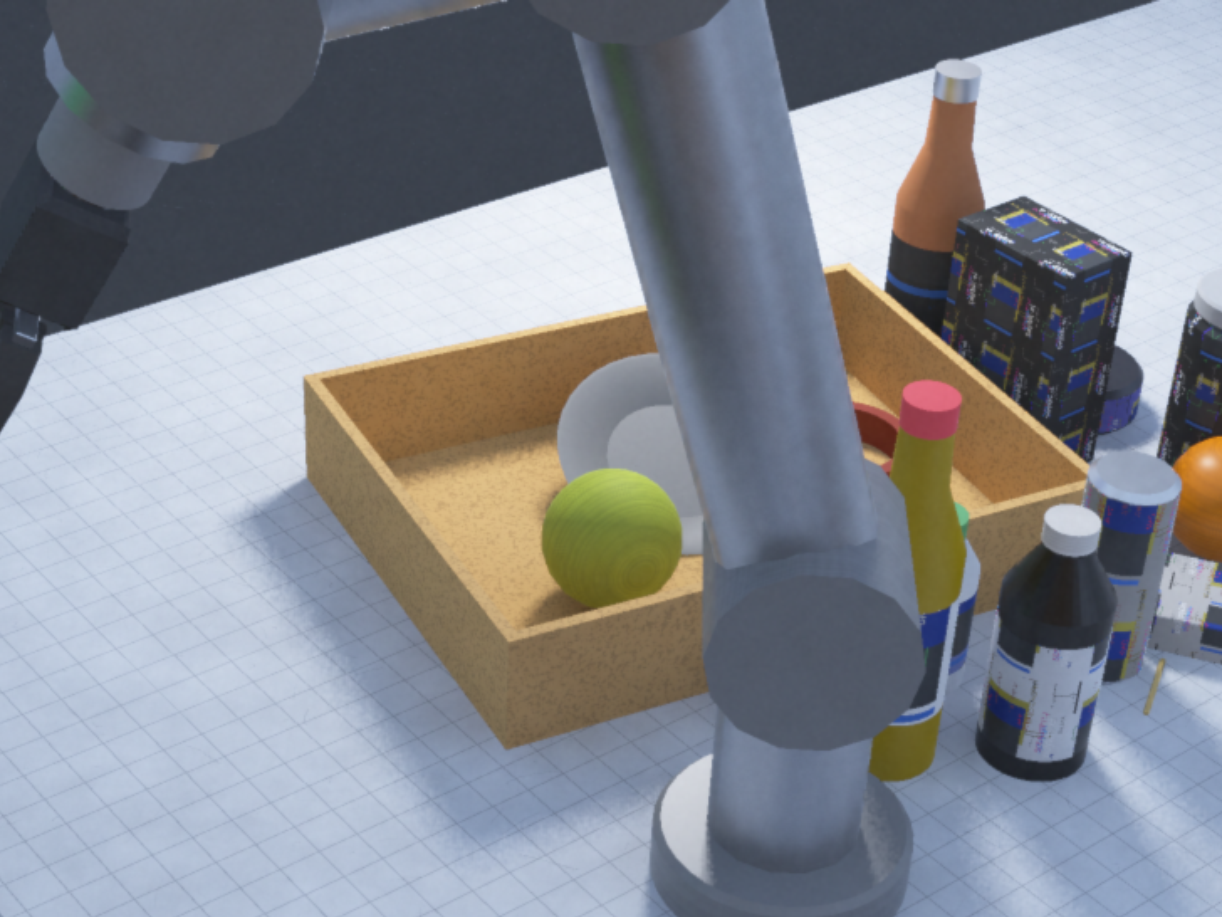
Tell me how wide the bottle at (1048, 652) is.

0.06 meters

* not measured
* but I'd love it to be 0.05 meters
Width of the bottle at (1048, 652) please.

0.06 meters

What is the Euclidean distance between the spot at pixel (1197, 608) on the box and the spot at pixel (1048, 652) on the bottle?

0.19 meters

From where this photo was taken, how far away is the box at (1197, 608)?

1.45 meters

